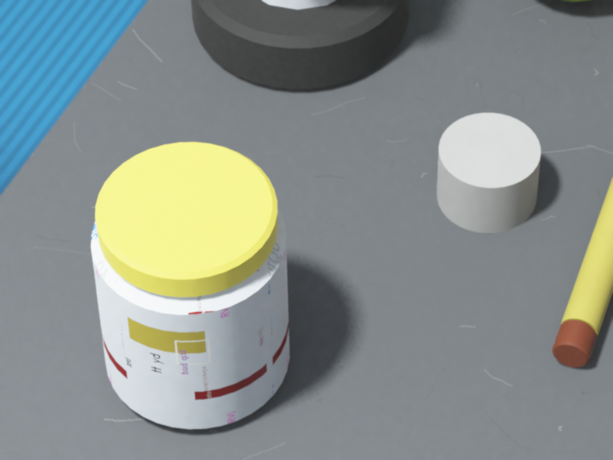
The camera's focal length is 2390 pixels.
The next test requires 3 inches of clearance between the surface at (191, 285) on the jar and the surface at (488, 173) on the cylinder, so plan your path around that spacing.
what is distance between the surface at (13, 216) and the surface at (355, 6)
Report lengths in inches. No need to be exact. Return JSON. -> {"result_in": 7}
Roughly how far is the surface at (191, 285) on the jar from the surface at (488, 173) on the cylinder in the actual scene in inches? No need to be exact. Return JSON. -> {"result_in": 7}
